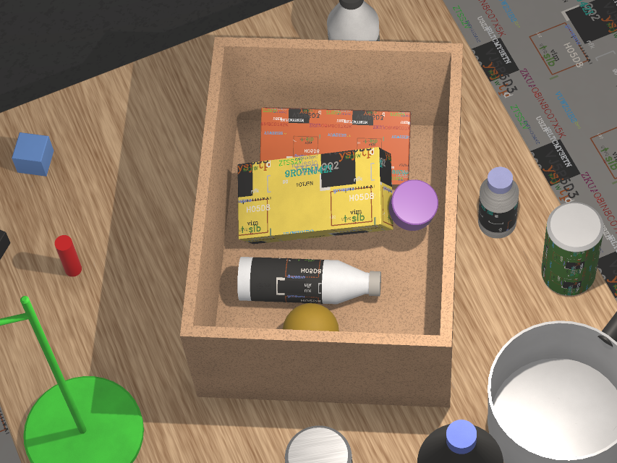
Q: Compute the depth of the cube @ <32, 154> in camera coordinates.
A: Approximately 2.27 m
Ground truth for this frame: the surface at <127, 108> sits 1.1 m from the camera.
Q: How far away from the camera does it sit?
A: 1.1 m
